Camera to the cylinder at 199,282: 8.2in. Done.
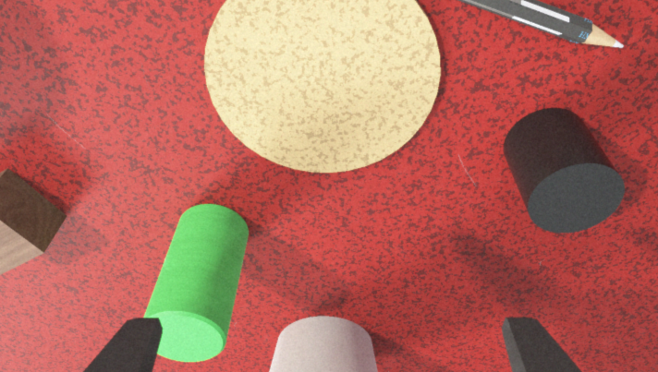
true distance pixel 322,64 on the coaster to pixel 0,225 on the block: 6.2in
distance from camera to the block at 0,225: 8.8in
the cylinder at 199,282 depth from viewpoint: 8.2in
